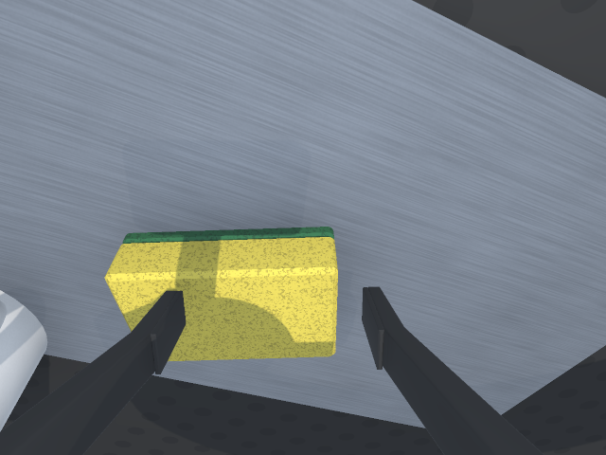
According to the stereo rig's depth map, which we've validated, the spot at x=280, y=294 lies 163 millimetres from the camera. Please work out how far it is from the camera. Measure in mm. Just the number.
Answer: 163
